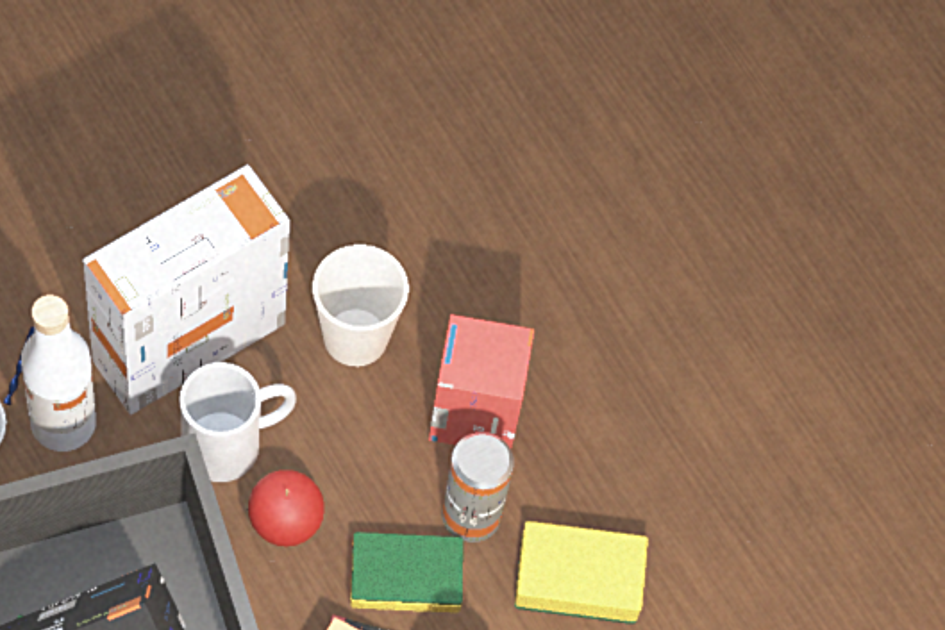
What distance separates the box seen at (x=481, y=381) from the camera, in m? Around 2.6 m.
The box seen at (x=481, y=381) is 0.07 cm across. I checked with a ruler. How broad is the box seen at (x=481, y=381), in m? Roughly 0.07 m. The 0.07 cm figure must have the wrong number or unit.
